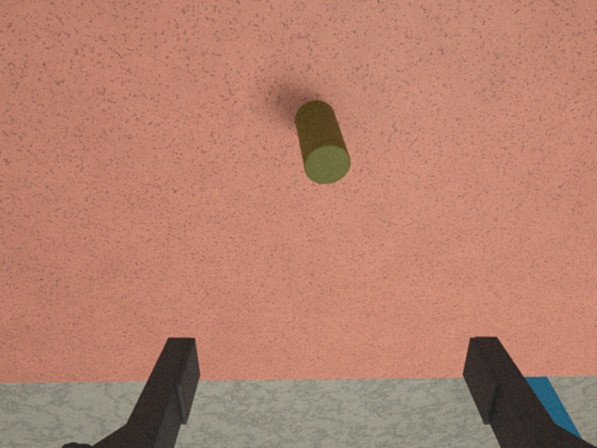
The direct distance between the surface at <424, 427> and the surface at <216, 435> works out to 118.1 centimetres.
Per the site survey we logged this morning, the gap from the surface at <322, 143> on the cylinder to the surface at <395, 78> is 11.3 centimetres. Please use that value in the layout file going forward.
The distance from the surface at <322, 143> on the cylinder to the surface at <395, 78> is 11.3 centimetres.
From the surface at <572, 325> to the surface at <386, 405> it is 176.8 centimetres.
